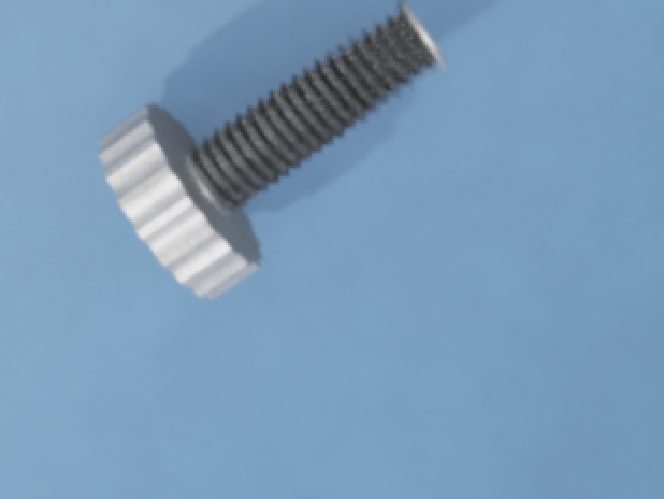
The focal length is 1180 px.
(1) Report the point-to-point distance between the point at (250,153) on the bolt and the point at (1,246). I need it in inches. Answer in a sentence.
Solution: My estimate is 3.2 in.
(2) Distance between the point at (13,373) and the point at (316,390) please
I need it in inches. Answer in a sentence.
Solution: That's roughly 3.4 in.
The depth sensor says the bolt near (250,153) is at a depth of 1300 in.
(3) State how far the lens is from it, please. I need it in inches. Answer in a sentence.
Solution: Roughly 10.9 in. The 1300 in figure must have the wrong number or unit.
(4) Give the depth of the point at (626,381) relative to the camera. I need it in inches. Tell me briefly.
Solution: Around 13.5 in.
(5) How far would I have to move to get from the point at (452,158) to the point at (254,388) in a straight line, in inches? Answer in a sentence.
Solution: They're about 3.3 in apart.
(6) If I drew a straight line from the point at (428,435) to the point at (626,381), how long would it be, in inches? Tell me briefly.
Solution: Around 2.2 in, point to point.
